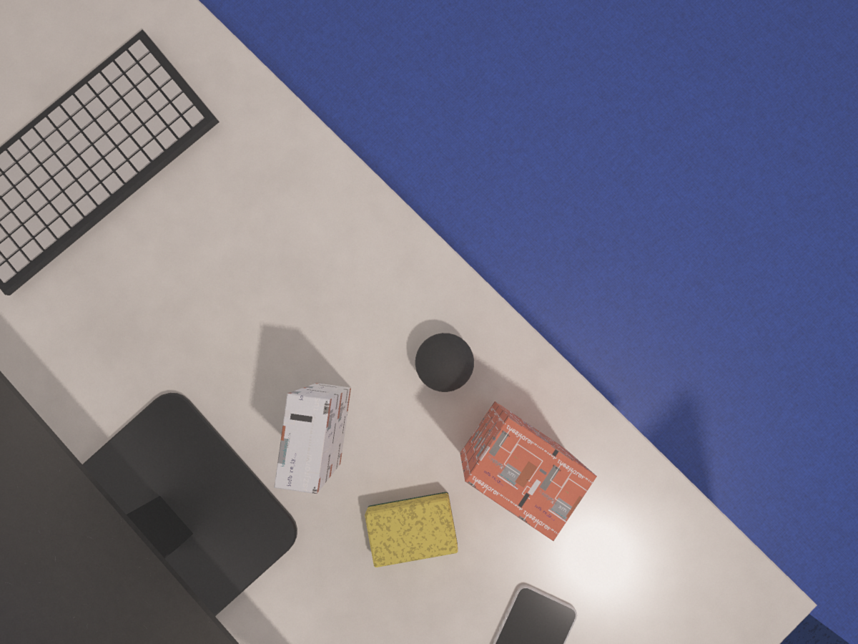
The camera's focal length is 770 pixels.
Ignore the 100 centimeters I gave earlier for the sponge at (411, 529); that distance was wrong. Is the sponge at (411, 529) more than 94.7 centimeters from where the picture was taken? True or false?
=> false
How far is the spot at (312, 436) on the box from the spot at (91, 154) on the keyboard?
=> approximately 41.9 centimeters
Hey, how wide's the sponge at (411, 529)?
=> approximately 6.3 centimeters
